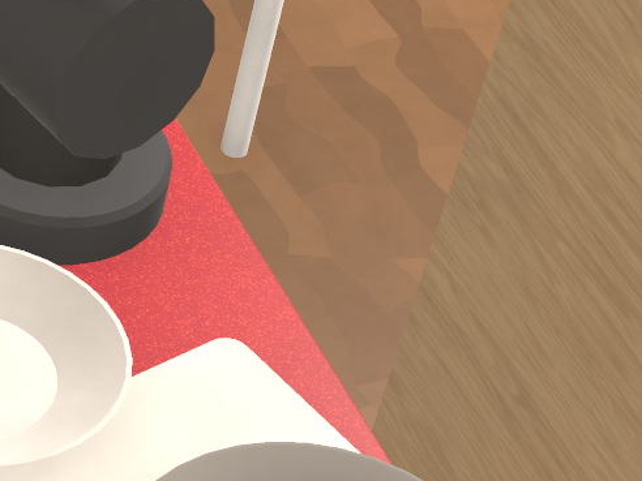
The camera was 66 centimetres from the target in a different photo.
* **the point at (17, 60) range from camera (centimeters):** 120
